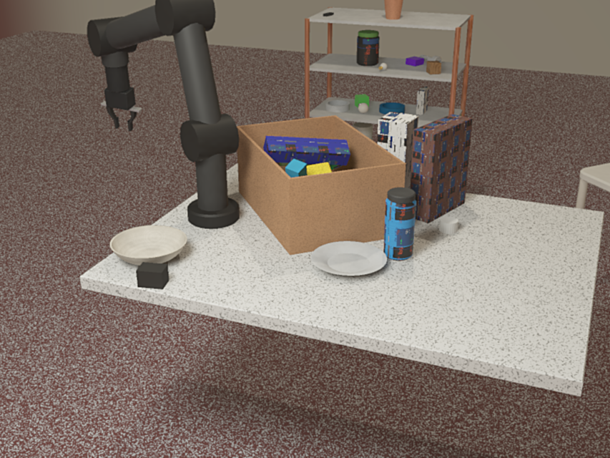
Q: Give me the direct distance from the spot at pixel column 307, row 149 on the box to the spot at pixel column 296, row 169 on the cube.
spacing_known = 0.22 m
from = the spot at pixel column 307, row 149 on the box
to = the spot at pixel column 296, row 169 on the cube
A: 0.22 m
